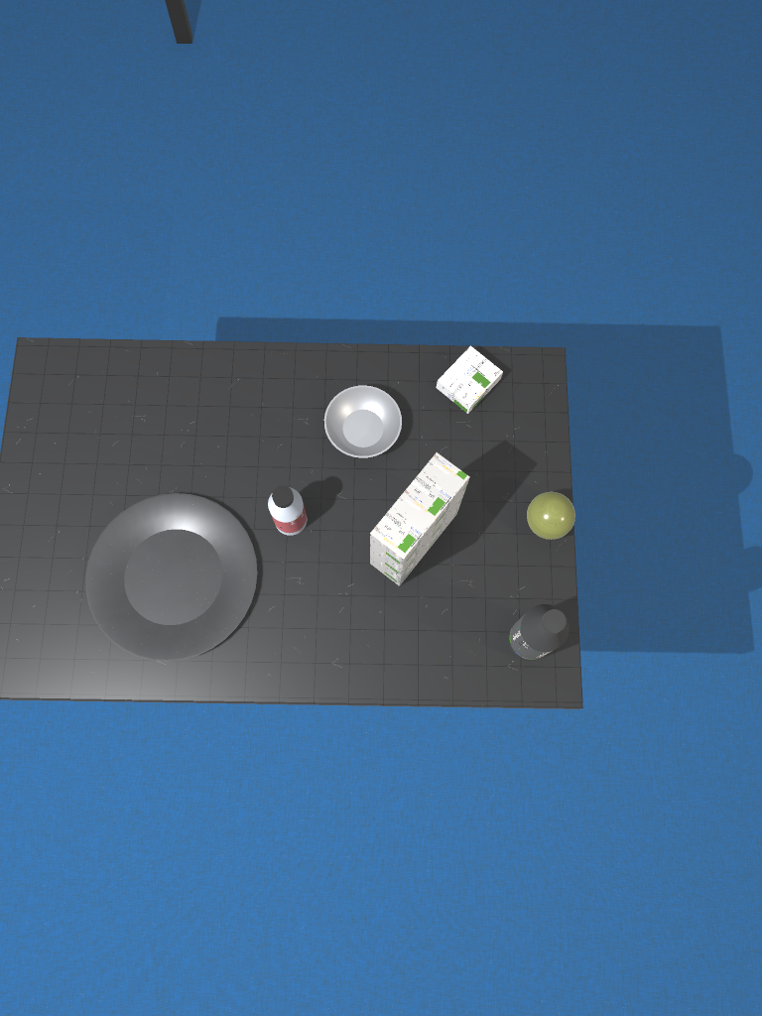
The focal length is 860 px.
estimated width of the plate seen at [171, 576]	26 cm.
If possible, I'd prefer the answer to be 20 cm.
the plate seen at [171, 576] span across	26 cm.
